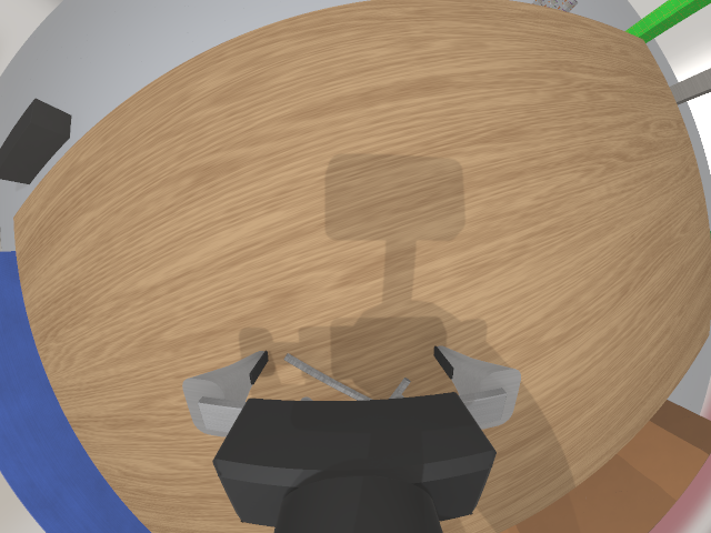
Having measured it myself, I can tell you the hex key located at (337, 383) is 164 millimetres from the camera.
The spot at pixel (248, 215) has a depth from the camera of 161 millimetres.
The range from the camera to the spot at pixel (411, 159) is 162 millimetres.
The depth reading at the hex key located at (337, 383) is 164 millimetres.
